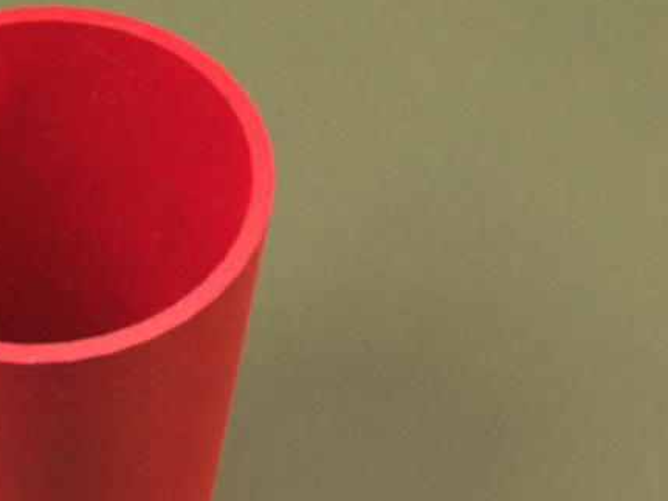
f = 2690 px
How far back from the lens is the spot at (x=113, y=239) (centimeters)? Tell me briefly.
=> Somewhere near 44.3 centimetres.
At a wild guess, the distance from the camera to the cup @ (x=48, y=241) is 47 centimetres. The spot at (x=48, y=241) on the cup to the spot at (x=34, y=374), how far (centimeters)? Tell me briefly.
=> About 7.4 centimetres apart.
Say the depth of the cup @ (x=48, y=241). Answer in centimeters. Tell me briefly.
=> Roughly 44.5 centimetres from the viewpoint.
